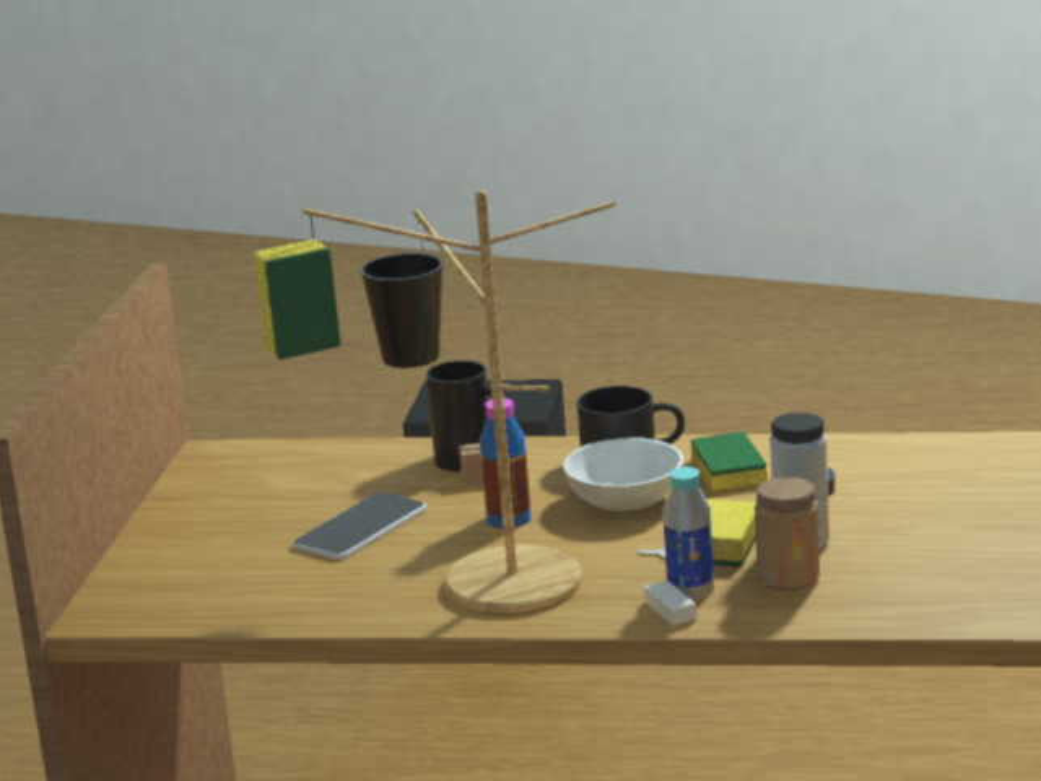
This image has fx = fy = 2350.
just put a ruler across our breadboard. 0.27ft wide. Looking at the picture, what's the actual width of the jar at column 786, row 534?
0.2ft
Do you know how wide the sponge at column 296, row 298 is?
0.2ft
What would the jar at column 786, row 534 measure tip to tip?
0.4ft
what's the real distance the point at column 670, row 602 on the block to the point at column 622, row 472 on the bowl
1.2ft
